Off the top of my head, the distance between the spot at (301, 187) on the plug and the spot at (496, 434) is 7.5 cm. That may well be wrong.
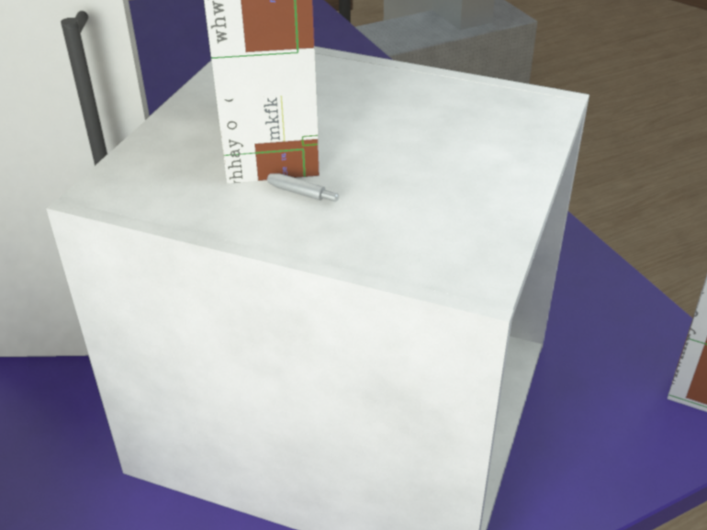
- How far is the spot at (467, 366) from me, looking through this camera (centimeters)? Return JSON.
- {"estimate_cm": 49.8}
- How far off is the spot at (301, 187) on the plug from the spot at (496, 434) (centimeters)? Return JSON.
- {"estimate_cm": 30.4}
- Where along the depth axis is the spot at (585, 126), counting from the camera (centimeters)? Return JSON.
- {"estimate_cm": 292.7}
